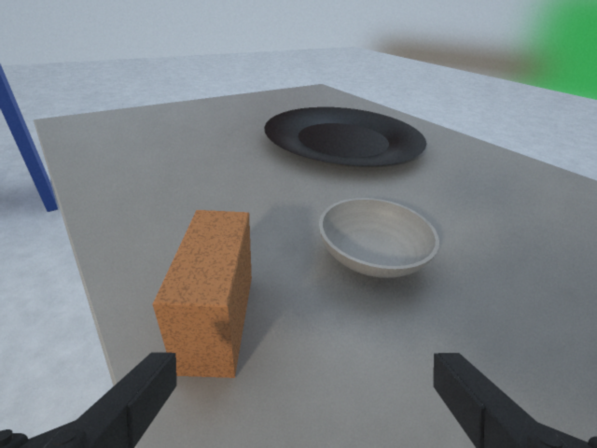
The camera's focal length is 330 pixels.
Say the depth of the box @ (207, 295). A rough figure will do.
6 inches
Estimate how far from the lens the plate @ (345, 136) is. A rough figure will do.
20 inches
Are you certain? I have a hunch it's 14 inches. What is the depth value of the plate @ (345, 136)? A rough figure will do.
20 inches
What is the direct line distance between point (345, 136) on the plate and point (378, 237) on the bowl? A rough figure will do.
10 inches
